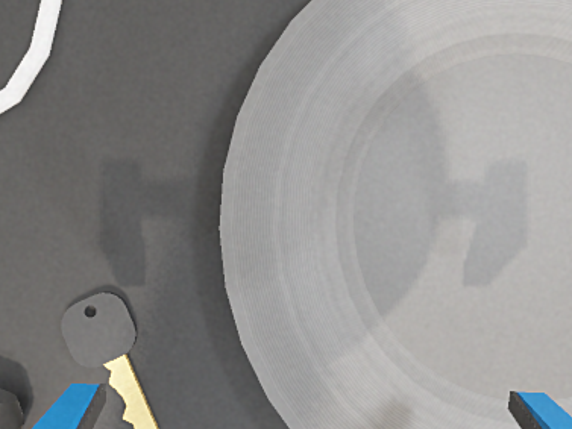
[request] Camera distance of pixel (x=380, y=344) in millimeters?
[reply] 186 mm.
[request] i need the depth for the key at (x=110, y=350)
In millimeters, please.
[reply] 181 mm.
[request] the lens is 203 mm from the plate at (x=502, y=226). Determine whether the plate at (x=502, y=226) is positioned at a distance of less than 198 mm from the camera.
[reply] No.
